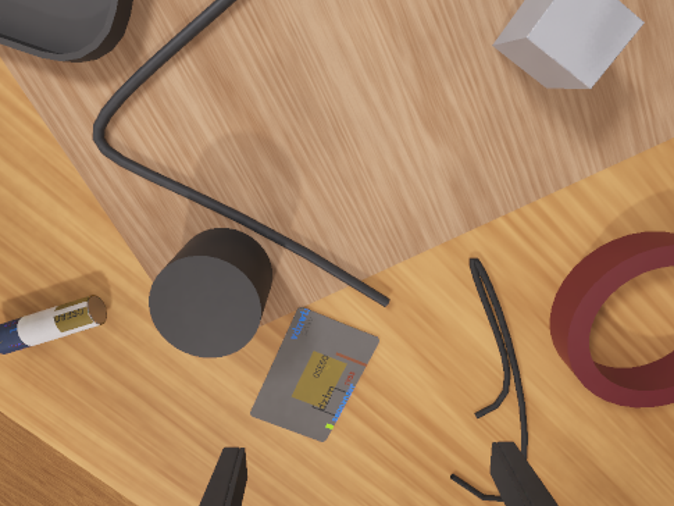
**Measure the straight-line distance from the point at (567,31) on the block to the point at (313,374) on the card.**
Somewhere around 22.1 cm.

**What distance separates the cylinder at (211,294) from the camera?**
It's about 23.5 cm away.

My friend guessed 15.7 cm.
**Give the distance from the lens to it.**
The camera is 23.5 cm from the cylinder at (211,294).

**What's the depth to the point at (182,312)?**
The point at (182,312) sits about 23.8 cm away.

